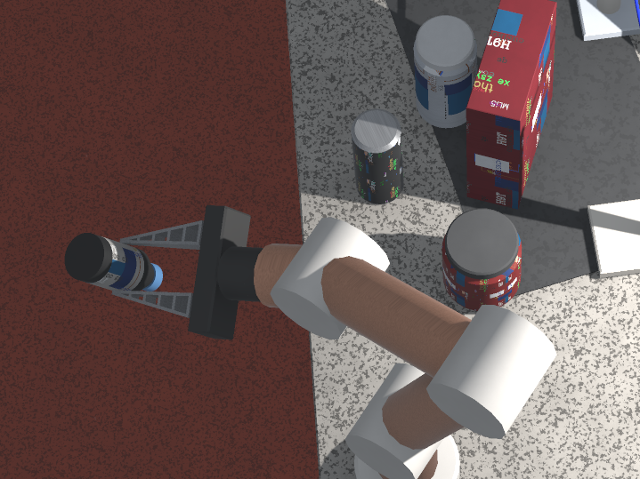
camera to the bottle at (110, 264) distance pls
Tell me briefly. I'd say 2.84 m.
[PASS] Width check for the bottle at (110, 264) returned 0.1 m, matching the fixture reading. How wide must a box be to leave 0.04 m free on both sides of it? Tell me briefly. That would be 0.18 m.
